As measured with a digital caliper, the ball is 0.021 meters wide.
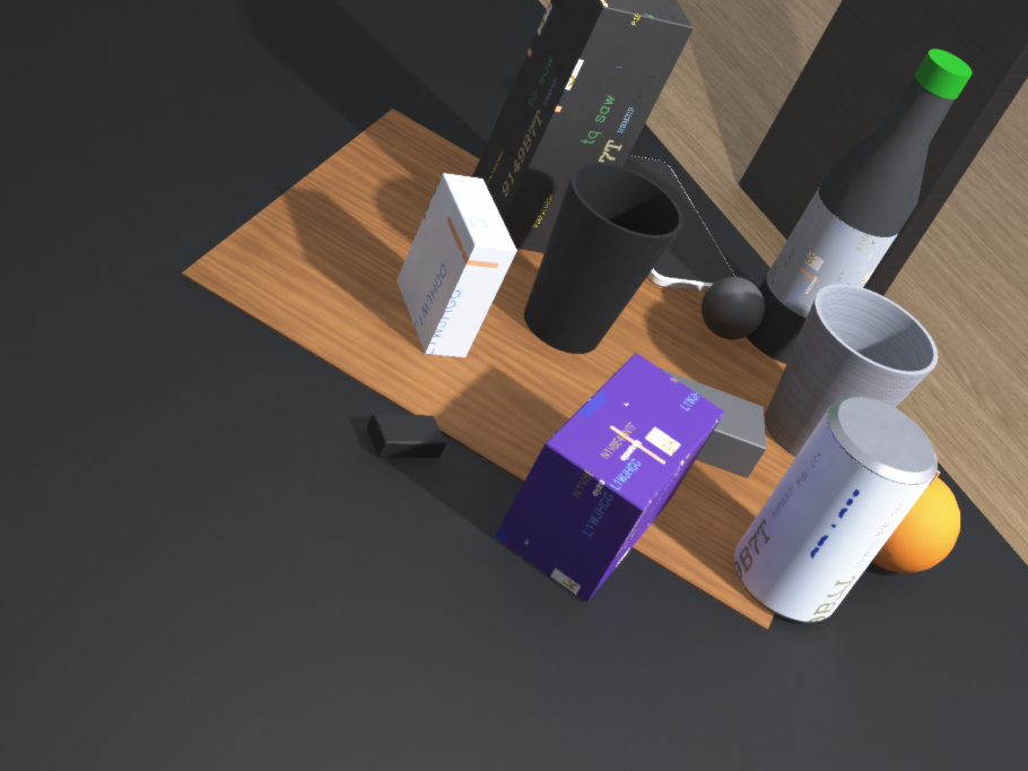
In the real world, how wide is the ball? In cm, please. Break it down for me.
Actual size = 2.1 cm (your figure)
Answer: 2.1 cm
